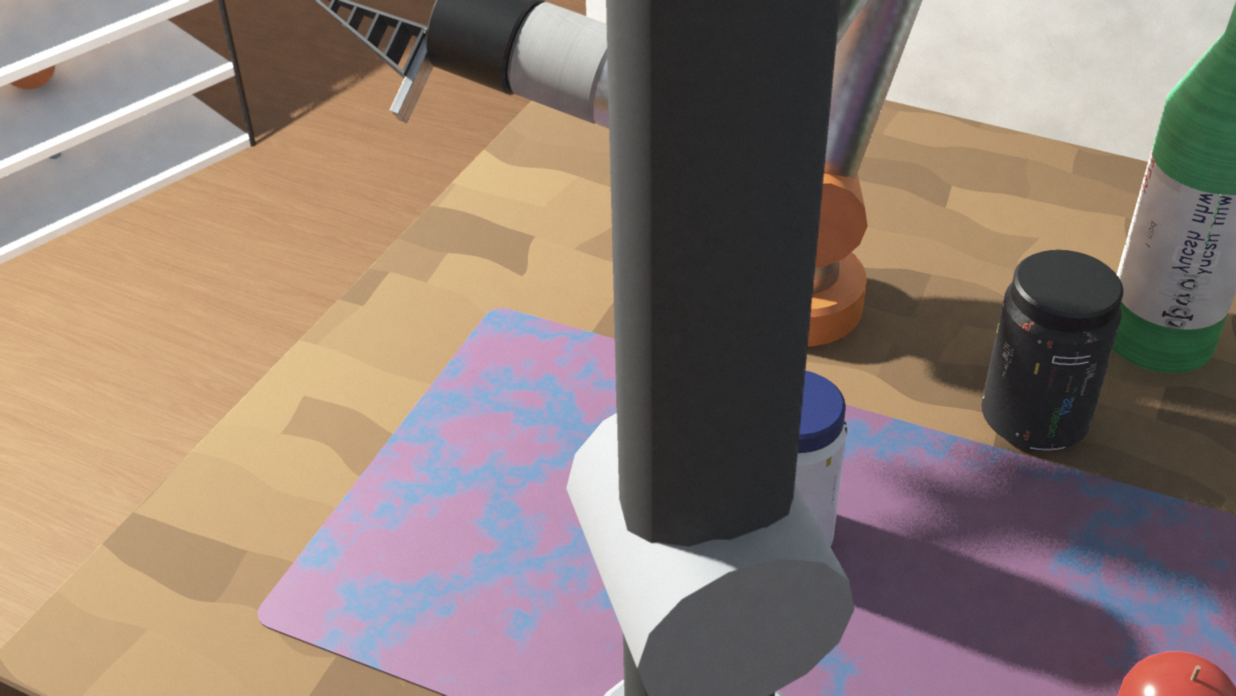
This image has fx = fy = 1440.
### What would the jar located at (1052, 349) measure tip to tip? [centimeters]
Roughly 12.9 centimetres at its longest.

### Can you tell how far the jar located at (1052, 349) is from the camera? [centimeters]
Roughly 87.2 centimetres from the viewpoint.

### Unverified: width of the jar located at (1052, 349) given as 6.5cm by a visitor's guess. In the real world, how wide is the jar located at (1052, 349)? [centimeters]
Roughly 6.9 centimetres.

